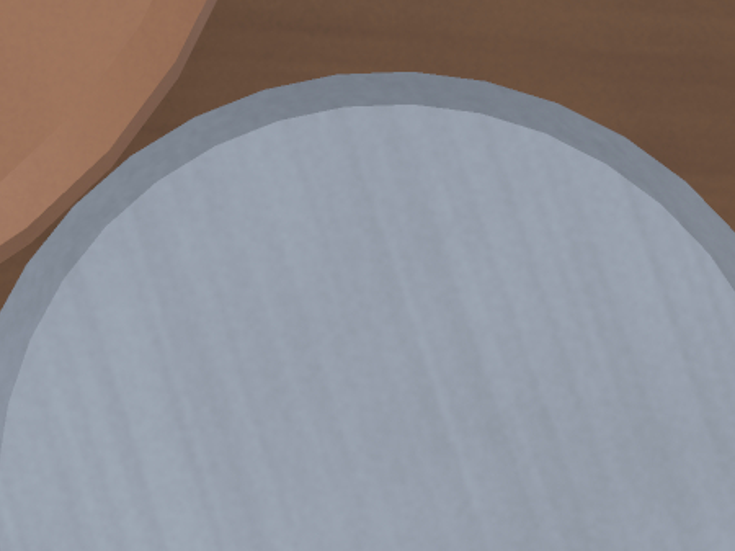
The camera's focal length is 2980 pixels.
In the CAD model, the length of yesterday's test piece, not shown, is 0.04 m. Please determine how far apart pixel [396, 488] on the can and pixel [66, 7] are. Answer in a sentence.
The straight-line distance between pixel [396, 488] on the can and pixel [66, 7] is 0.12 m.
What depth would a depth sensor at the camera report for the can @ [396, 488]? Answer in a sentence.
The can @ [396, 488] is at a depth of 0.246 m.
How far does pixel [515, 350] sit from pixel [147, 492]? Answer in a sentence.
The distance from pixel [147, 492] to pixel [515, 350] is 0.033 m.
